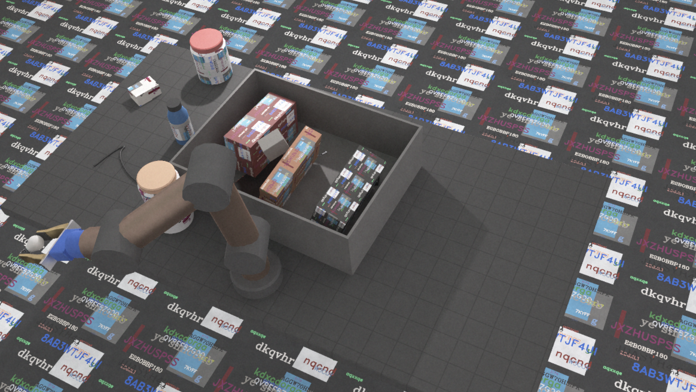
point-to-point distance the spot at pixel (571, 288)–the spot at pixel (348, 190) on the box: 1.4 ft
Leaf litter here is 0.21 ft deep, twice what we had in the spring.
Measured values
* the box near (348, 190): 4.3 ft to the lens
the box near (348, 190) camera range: 4.3 ft
